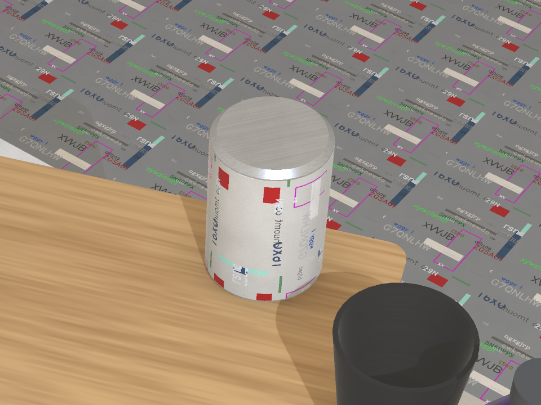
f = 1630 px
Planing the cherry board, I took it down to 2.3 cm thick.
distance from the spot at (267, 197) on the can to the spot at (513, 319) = 137.4 cm
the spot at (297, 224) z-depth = 96.1 cm
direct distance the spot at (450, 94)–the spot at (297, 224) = 168.7 cm
